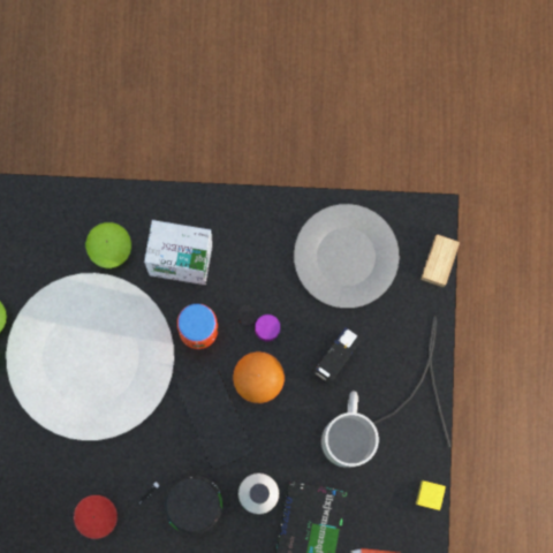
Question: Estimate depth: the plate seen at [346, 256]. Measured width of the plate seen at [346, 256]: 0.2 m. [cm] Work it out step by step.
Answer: Real size = 20.0 cm (as stated)
Opposite edges: (294, 255), (398, 255)
Size in pixels = 398 - 294 = 104 px
Focal length ≈ 1670 px
Distance = focal length × real size / size in pixels = 1670 × 20.0 / 104 = 321.2 cm
